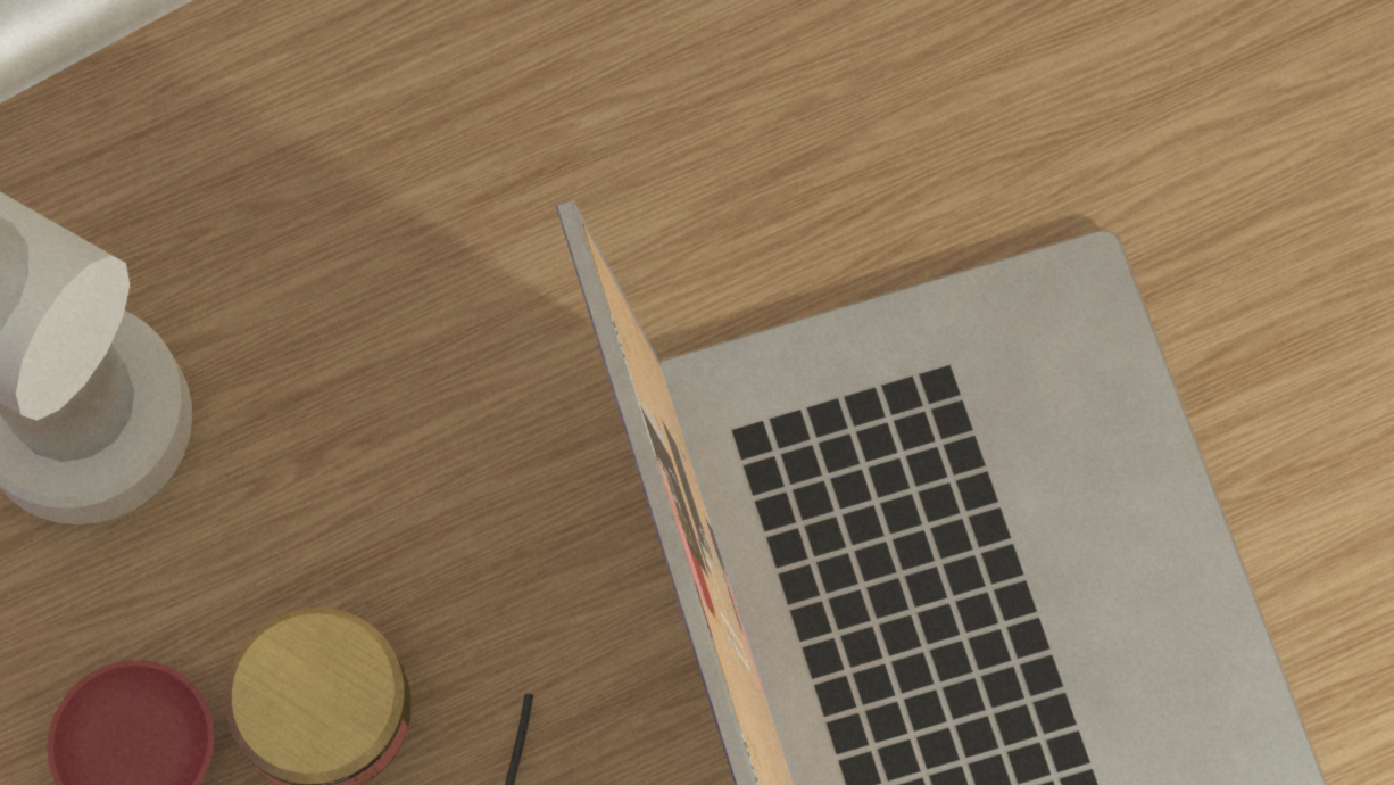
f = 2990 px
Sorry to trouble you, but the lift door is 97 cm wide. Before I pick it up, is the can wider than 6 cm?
yes

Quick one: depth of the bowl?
143 cm

